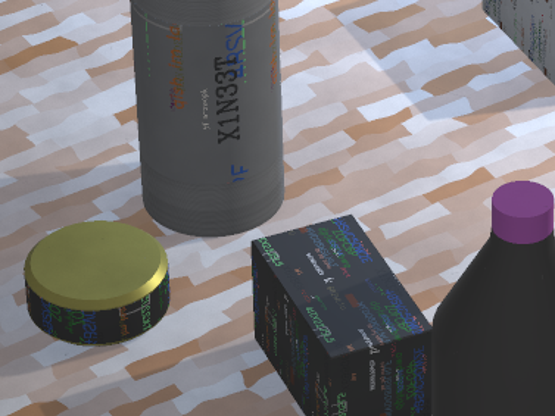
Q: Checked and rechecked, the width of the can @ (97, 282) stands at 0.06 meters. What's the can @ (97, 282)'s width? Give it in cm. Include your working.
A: True span ≈ 6.0 cm (from the question)
Answer: 6.0 cm
